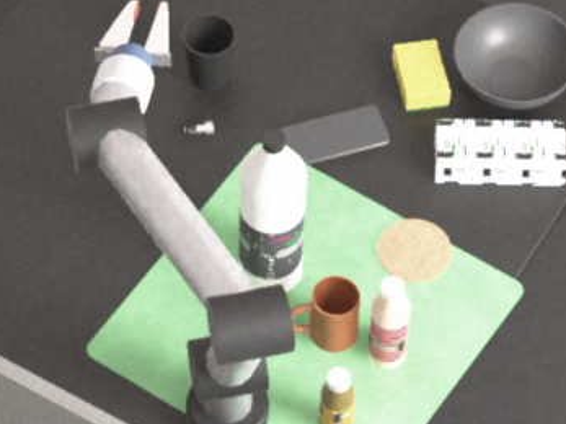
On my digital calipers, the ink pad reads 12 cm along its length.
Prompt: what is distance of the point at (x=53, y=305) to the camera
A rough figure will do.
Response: Approximately 397 cm

